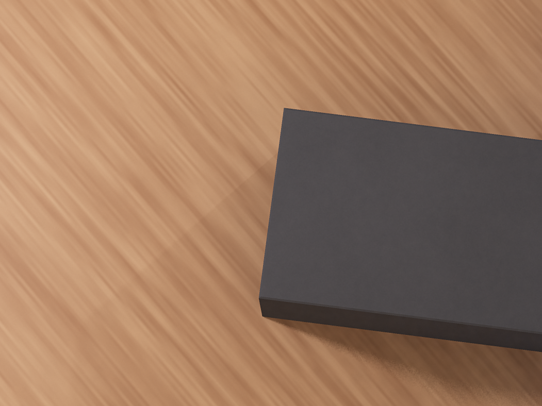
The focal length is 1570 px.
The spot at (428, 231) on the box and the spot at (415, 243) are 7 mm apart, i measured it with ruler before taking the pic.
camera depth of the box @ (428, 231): 632 mm
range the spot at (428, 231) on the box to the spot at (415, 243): 7 mm
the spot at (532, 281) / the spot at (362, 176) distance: 81 mm
